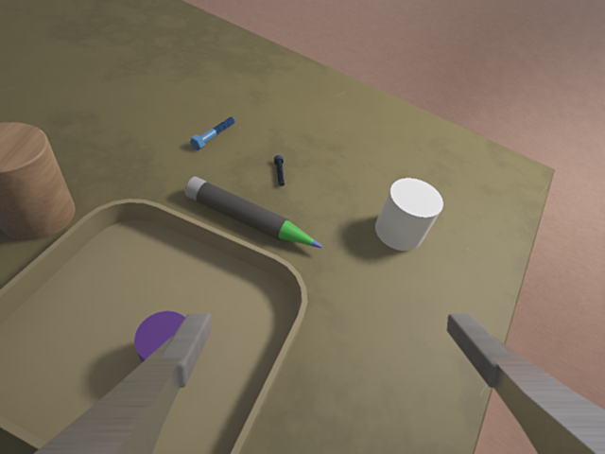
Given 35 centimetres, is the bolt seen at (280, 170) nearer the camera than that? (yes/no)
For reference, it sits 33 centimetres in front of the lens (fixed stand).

yes

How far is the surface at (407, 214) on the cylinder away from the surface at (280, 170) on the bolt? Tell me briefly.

11.3 centimetres

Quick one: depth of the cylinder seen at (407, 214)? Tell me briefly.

It's 27.4 centimetres away.

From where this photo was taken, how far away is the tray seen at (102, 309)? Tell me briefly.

The camera is 23.4 centimetres from the tray seen at (102, 309).

